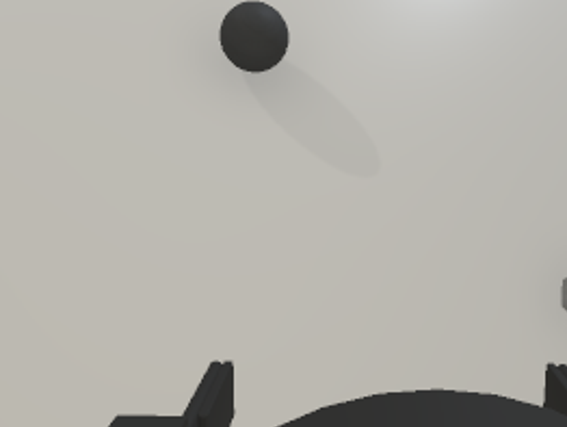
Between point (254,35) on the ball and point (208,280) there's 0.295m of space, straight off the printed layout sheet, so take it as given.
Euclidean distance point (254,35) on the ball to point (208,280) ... 0.295m
